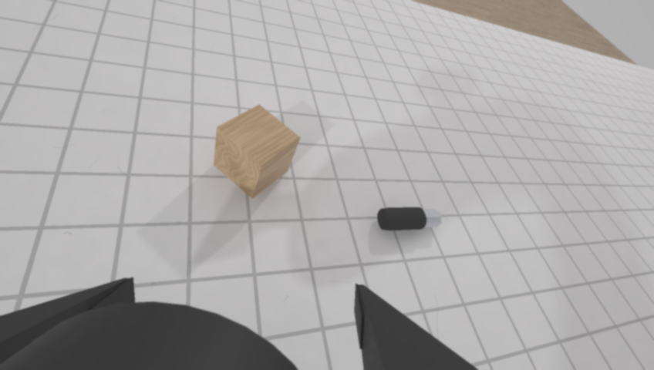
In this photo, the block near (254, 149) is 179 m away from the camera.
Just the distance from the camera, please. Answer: I think there's been a mix-up: it looks like 179 millimeters, not 179 m.
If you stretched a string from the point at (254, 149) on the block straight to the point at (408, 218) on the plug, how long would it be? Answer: Straight line: 110 millimeters.
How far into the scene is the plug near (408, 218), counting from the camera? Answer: Estimated at 216 millimeters.
